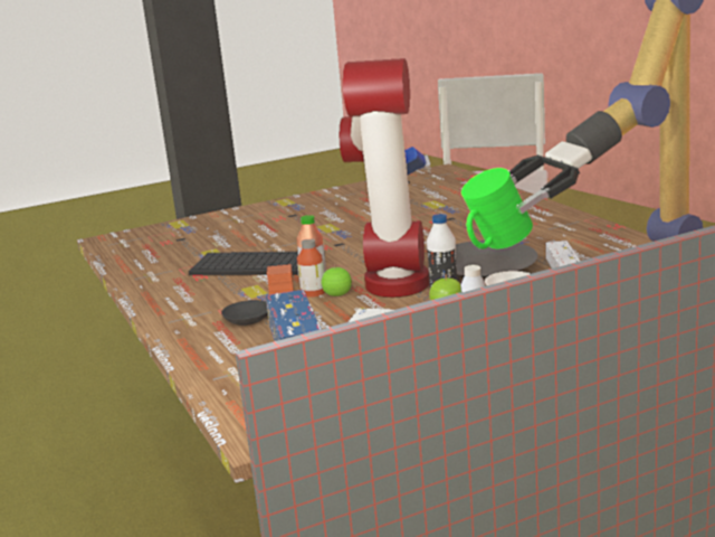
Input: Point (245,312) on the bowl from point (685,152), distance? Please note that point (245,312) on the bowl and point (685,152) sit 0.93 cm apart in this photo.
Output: It looks closer to 0.93 m, so I'd double-check that 0.93 cm.
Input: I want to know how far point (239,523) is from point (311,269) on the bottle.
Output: 0.89 m.
